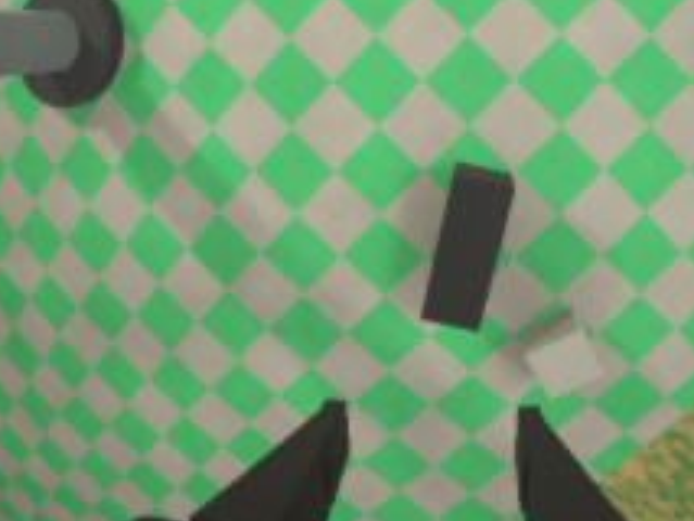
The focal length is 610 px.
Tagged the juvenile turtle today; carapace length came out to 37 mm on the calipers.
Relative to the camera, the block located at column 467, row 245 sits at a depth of 321 mm.
